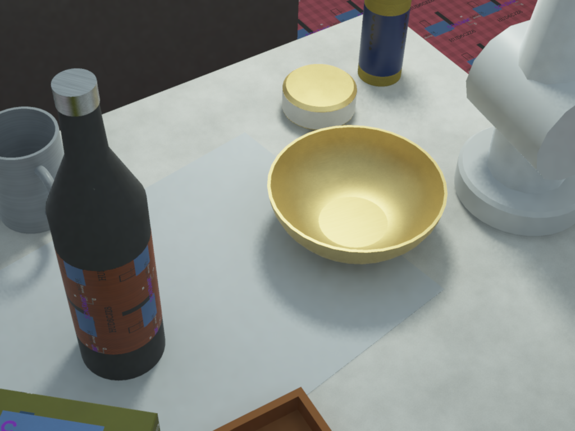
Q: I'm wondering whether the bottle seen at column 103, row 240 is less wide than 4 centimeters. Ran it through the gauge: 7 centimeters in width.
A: No.
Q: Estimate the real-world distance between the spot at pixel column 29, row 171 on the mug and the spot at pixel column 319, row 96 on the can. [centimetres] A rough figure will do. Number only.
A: 32
